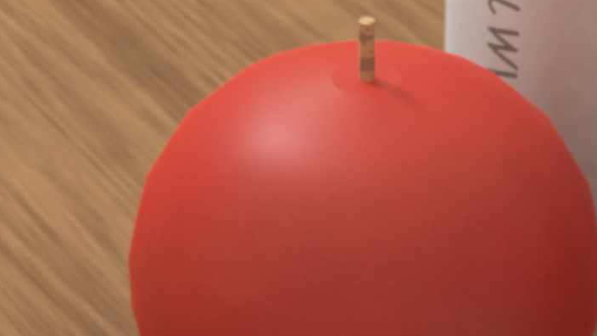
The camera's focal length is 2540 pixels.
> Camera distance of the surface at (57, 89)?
54.4 cm
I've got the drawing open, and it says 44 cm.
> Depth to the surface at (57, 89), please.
44 cm
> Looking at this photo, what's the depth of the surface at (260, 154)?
31.6 cm
